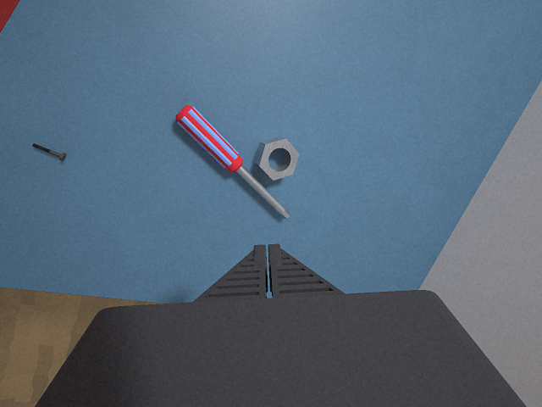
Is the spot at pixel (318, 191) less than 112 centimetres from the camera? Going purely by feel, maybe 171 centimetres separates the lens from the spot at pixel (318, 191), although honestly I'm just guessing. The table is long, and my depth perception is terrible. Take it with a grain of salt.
yes
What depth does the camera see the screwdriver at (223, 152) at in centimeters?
roughly 24 centimetres
